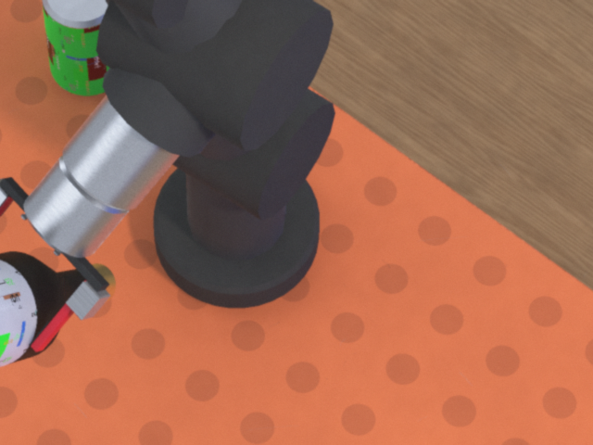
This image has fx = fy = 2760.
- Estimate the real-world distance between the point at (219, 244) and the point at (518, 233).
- around 3.6 feet
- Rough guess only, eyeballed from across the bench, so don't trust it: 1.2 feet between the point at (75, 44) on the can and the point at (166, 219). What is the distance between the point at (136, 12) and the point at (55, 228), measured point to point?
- around 0.7 feet
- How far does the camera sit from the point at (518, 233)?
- around 10.9 feet
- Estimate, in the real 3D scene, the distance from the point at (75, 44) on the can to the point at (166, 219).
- around 0.5 feet
